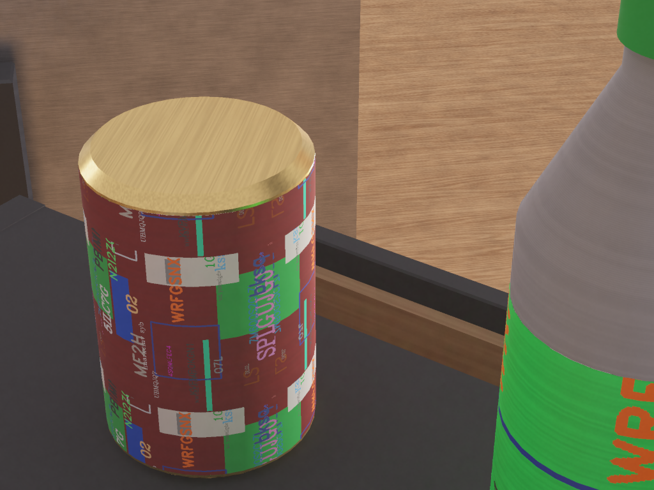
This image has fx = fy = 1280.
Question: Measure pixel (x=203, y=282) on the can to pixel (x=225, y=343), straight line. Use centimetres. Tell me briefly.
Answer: About 2.4 centimetres.

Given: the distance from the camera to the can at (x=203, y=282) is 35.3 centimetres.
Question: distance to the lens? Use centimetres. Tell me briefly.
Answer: From what you told me, 35.3 centimetres.

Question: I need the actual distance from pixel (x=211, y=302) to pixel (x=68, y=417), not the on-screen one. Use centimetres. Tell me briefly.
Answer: It comes to 9.2 centimetres.

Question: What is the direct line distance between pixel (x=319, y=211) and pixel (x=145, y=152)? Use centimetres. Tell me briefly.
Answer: Straight line: 160 centimetres.

